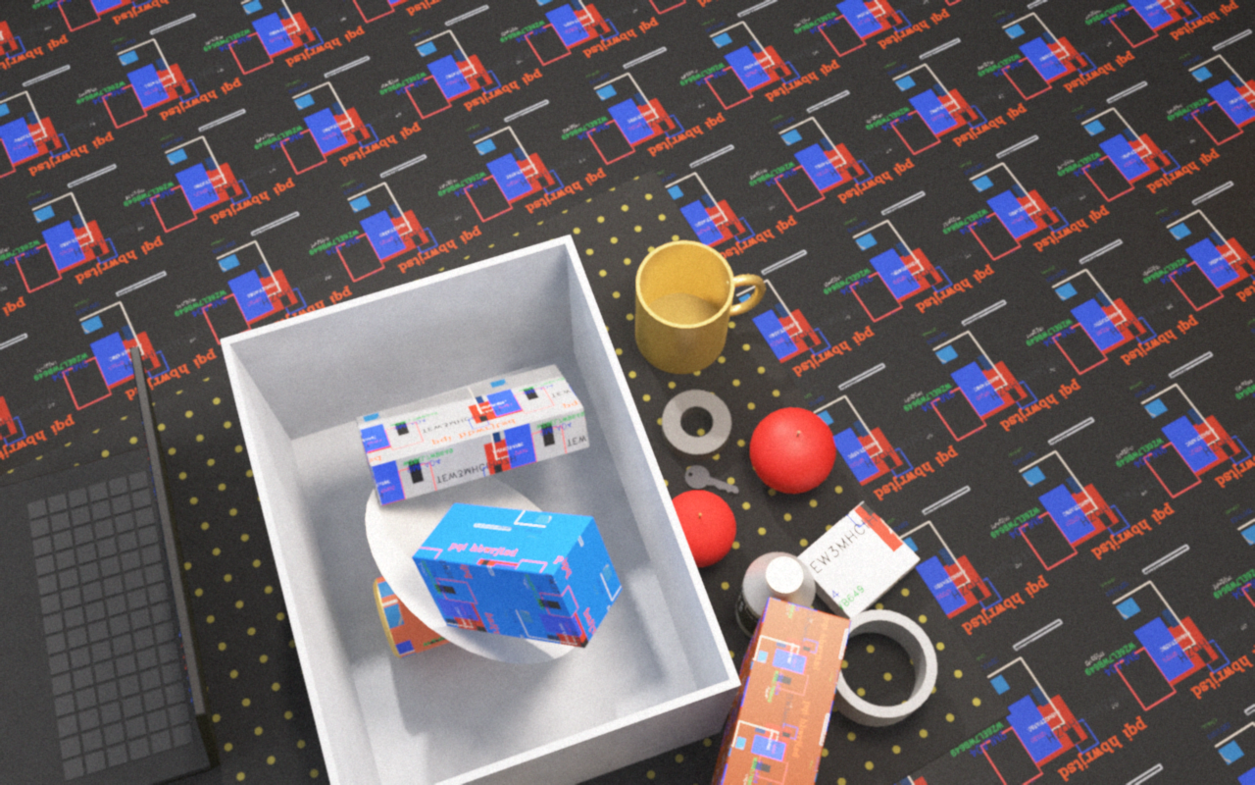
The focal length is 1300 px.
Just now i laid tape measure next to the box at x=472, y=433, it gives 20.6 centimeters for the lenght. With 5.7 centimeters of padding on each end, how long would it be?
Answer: 32 centimeters
